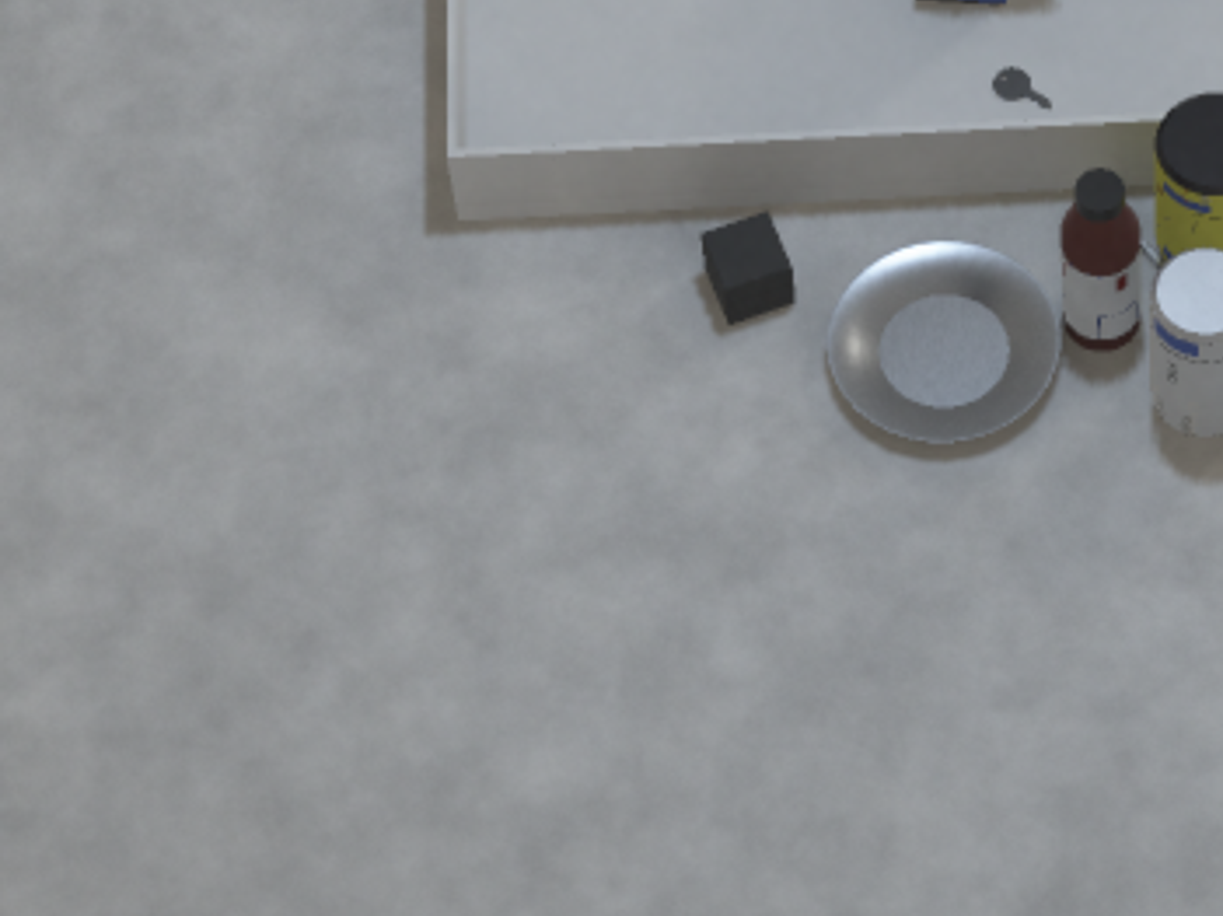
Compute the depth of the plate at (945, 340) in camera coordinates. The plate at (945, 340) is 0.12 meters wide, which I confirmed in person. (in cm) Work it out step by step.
Actual size = 12.0 cm (as stated)
Opposite edges: (829, 340), (1057, 340)
Size in the image = 1057 - 829 = 228 px
Focal length ~ 6170 px
Depth = focal length * actual size / size in the image = 6170 * 12.0 / 228 = 324.7 cm
